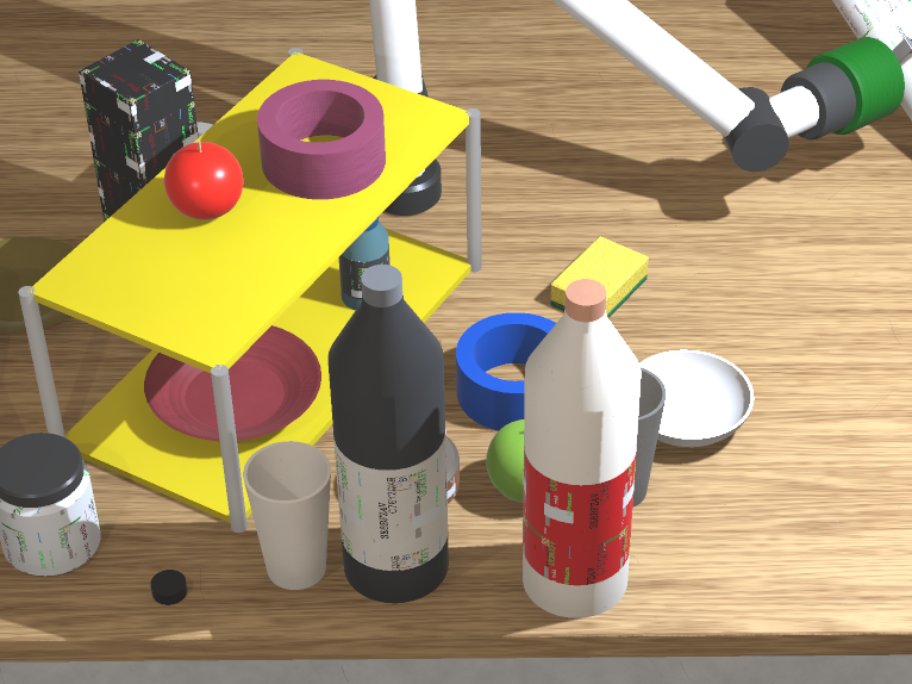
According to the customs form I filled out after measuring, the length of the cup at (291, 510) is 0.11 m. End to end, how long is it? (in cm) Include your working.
True size = 11.0 cm (from the question)
So the length is 11.0 cm.
